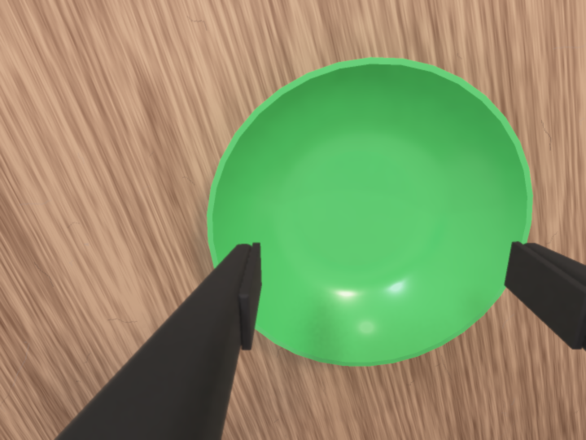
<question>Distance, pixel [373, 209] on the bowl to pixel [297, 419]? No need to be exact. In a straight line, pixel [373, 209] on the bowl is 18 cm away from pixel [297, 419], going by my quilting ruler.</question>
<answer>18 cm</answer>
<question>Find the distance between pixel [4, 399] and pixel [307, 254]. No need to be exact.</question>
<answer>26 cm</answer>
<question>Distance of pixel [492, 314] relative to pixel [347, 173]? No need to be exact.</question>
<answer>15 cm</answer>
